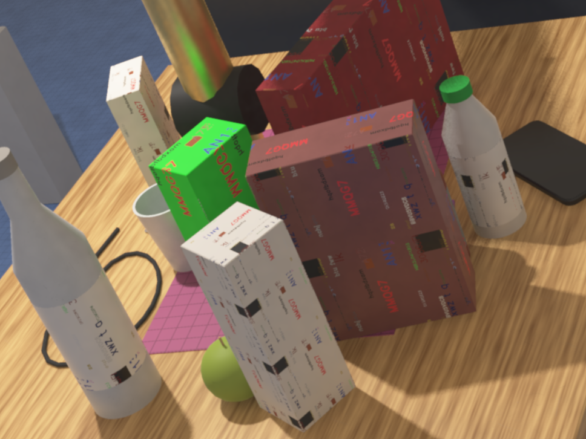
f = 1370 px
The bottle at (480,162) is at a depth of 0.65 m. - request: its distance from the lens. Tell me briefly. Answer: It's 0.65 m away.
